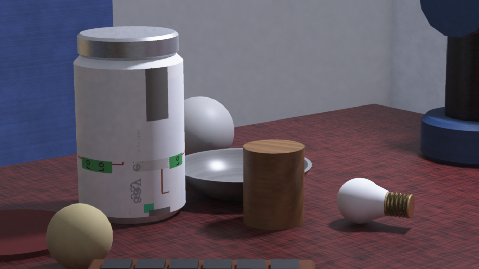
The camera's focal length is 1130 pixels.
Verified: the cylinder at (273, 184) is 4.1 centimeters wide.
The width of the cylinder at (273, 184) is 4.1 centimeters.
